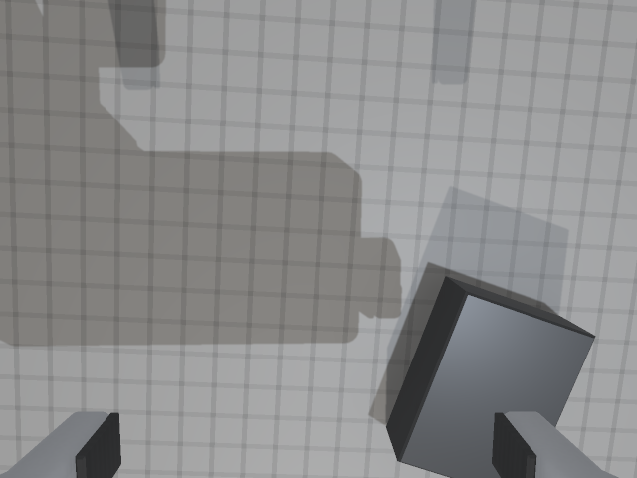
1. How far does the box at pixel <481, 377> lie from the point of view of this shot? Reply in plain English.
I'd say 16.4 centimeters.
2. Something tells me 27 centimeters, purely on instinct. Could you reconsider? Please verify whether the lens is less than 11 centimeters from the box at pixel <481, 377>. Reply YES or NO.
NO.
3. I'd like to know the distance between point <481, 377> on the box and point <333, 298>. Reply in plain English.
5.6 centimeters
